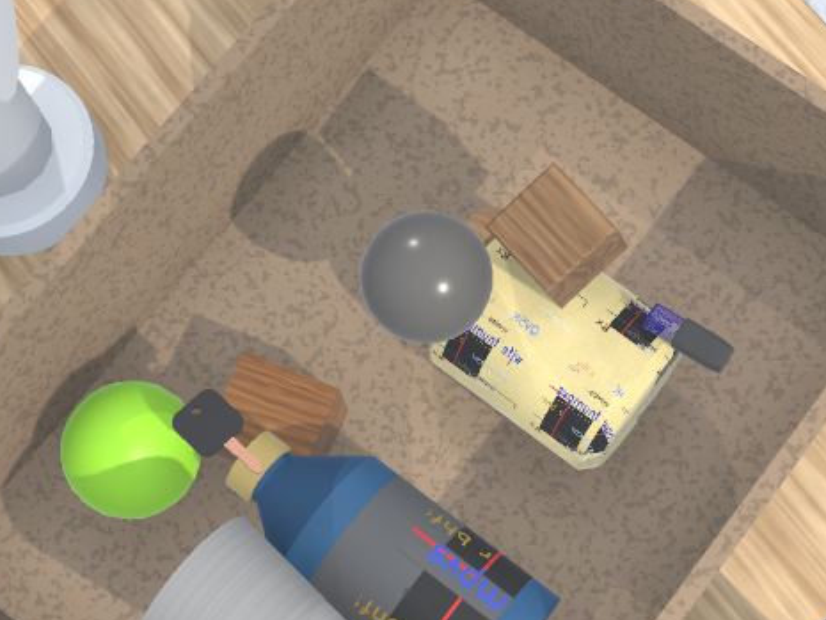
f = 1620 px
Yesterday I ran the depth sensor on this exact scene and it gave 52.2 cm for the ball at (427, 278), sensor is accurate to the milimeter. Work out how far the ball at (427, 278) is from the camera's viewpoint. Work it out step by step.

Distance = 52.2 cm, as given
There's nothing to calculate: the depth is 52.2 cm.
